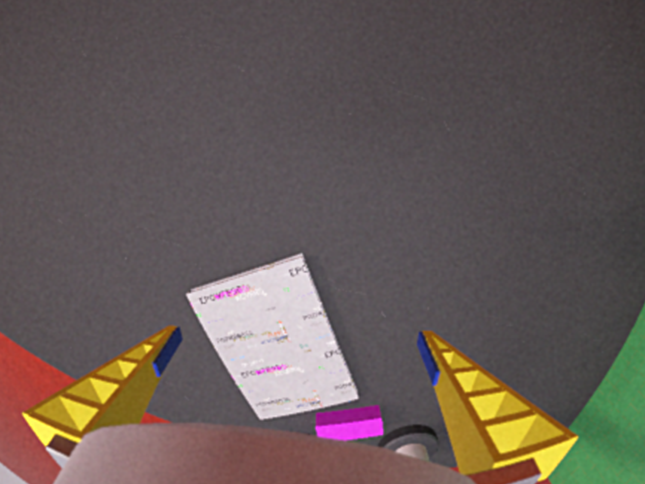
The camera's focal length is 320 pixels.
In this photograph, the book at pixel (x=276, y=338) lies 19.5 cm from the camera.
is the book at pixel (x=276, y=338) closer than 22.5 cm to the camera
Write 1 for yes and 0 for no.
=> 1
